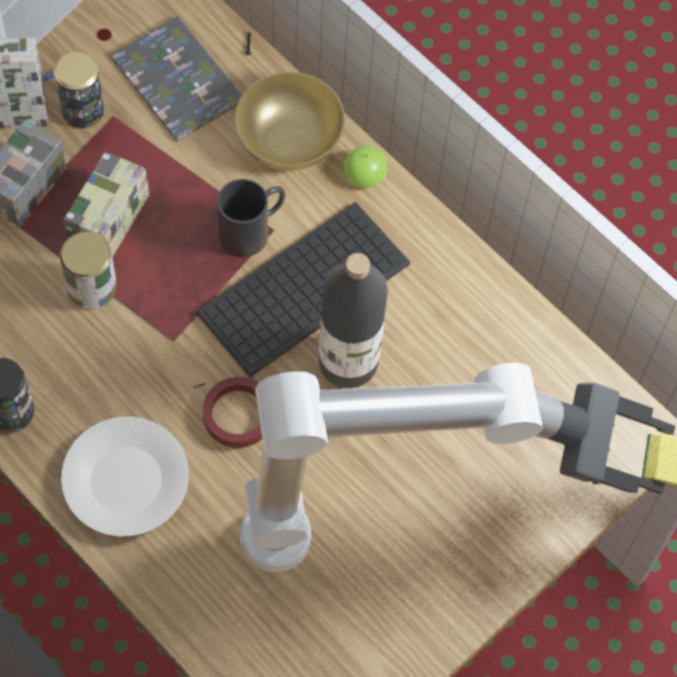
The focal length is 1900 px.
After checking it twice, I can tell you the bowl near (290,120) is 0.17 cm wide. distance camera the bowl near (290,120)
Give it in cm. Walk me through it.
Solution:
0.17 cm can't be right, so I'll go by the picture.
Real size ≈ 16.6 cm
Opposite edges: (235, 121), (344, 121)
Size in pixels = 344 − 235 = 109 px
Distance from the camera = focal length × real size ÷ size in pixels = 1900 × 16.6 ÷ 109 = 289.4 cm
